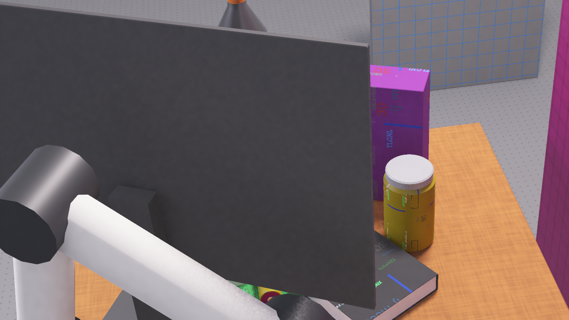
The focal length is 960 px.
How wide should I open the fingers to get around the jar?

0.08 meters

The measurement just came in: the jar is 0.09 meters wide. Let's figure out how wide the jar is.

0.09 meters

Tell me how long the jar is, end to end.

0.18 meters

